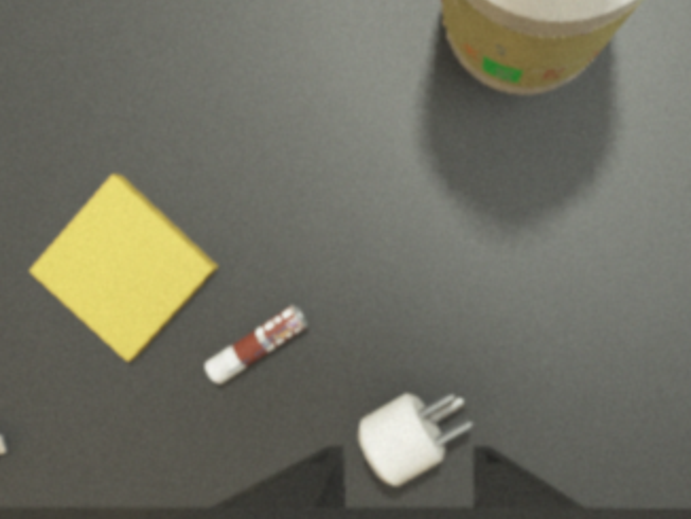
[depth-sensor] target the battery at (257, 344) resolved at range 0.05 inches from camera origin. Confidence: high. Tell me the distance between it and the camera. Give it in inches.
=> About 11.2 inches, going by the photo. Is 0.05 inches a typo?
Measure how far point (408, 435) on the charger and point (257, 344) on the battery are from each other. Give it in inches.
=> 2.8 inches
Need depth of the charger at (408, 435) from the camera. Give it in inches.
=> 10.1 inches
